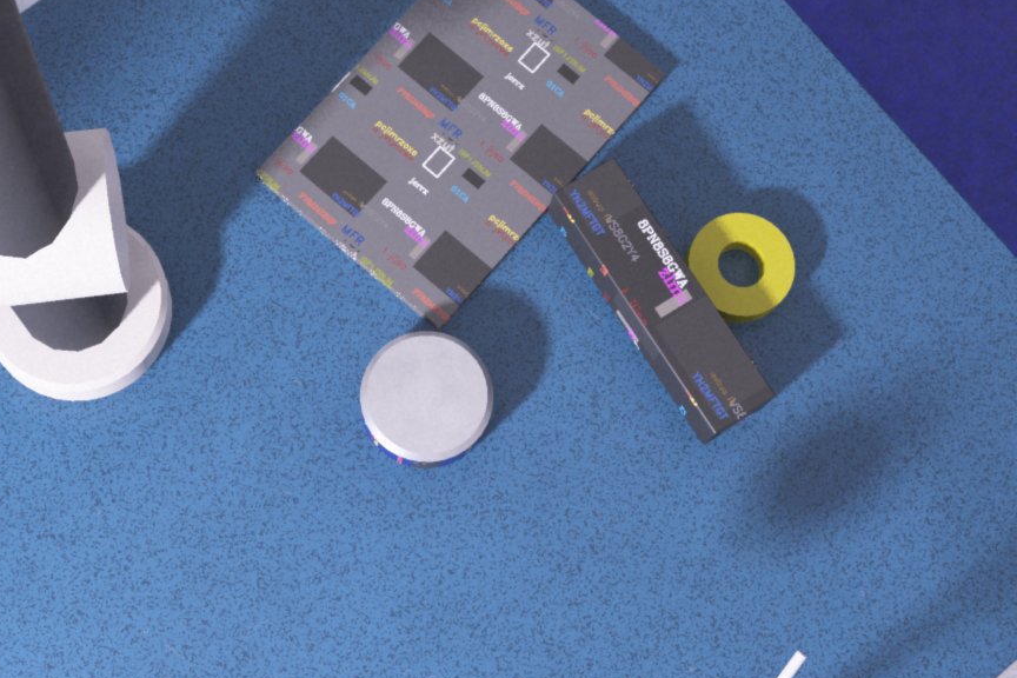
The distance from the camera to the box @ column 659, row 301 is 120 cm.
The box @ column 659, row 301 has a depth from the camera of 120 cm.
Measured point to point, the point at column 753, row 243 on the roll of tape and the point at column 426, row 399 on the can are 25 cm apart.
